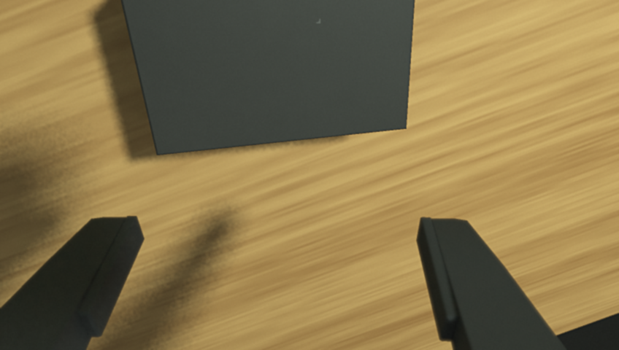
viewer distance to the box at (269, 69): 15cm
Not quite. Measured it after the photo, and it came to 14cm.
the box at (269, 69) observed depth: 14cm
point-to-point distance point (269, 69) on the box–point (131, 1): 4cm
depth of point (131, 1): 12cm
